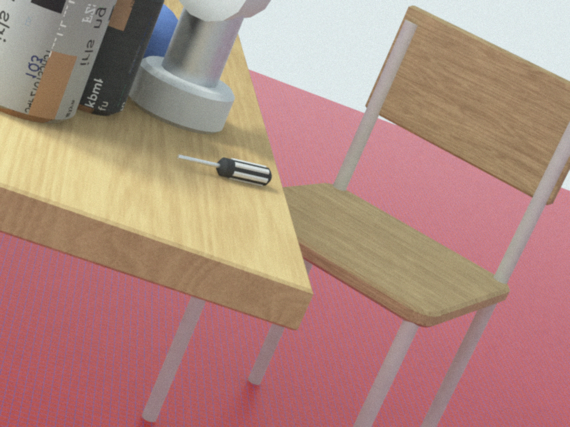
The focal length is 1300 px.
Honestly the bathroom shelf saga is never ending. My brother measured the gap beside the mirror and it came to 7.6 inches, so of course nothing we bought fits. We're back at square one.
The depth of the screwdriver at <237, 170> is 37.6 inches.
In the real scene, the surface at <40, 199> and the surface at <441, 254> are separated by 68.8 inches, point to point.
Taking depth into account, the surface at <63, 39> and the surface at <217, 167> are 5.9 inches apart.
